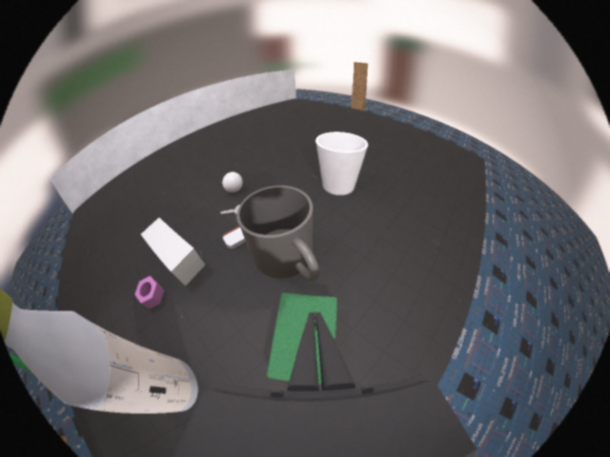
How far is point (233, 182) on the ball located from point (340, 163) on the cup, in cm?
Looks like 20 centimeters.
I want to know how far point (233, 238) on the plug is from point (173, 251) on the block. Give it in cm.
About 9 centimeters.
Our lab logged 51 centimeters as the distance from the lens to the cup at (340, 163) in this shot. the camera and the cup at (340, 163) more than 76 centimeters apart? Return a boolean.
False
